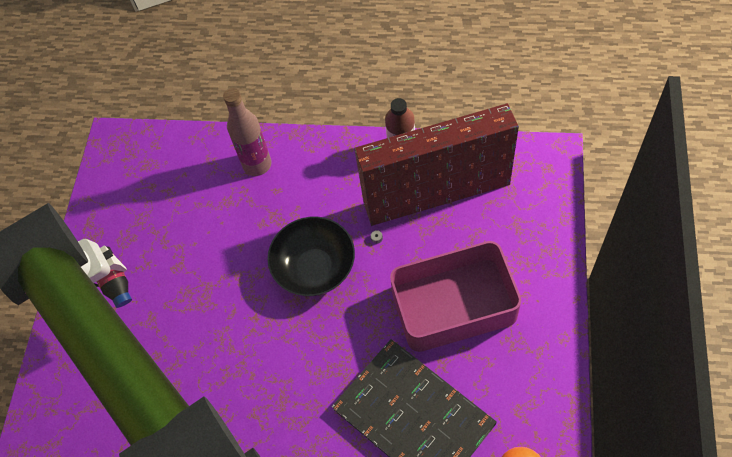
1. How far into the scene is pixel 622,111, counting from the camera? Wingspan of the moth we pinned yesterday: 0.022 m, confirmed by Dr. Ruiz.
approx. 2.51 m
